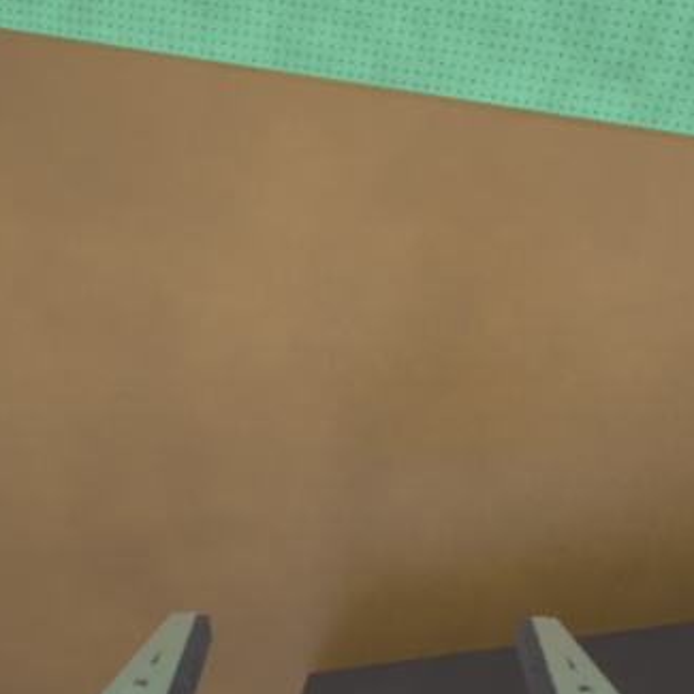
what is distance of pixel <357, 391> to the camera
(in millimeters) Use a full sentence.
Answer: Along the camera's viewing axis, pixel <357, 391> is 173 mm out.
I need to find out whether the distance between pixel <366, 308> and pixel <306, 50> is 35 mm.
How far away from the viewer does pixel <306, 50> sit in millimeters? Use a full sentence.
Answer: Pixel <306, 50> is at a depth of 988 mm.
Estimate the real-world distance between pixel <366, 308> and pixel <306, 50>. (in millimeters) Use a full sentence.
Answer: A string stretched from pixel <366, 308> to pixel <306, 50> would measure 909 mm.
